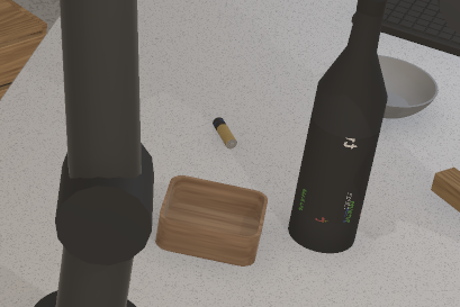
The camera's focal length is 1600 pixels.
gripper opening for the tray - 0.12 m
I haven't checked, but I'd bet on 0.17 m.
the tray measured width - 0.12 m
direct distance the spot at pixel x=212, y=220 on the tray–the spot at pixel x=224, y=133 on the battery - 0.18 m
